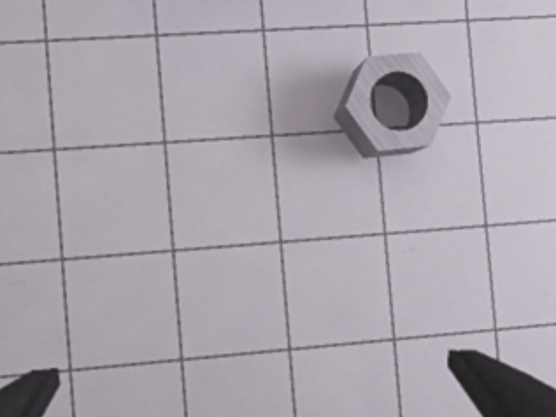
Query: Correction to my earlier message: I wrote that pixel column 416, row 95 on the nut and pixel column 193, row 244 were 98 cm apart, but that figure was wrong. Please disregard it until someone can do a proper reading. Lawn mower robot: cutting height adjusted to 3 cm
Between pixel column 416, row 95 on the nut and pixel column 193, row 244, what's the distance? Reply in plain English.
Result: Roughly 11.3 cm.
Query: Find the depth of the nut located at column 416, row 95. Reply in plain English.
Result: Depth: 26.2 cm.
